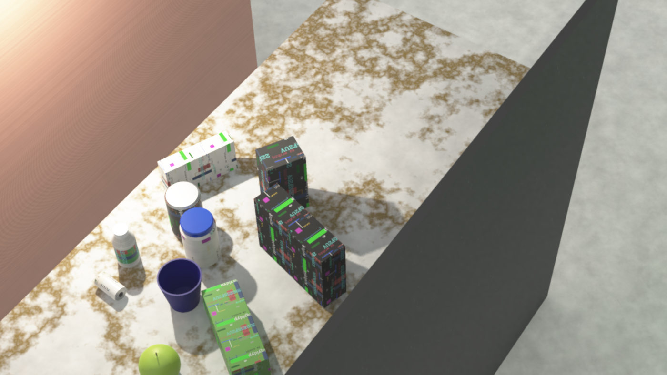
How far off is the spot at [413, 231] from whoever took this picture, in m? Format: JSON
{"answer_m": 1.85}
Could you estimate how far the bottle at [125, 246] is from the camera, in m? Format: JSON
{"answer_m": 2.23}
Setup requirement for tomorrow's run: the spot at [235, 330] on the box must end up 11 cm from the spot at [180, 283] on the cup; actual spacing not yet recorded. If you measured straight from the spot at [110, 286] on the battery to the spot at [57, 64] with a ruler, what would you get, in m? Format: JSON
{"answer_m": 0.6}
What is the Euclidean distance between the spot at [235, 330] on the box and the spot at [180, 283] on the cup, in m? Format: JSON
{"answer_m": 0.2}
